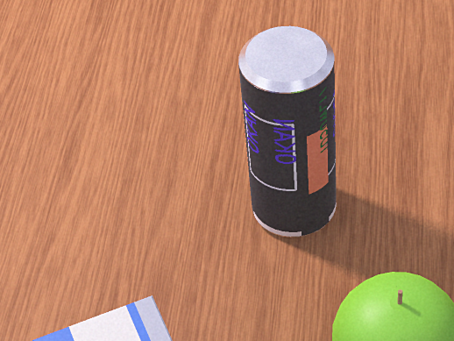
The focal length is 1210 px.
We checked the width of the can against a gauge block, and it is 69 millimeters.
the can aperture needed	69 millimeters
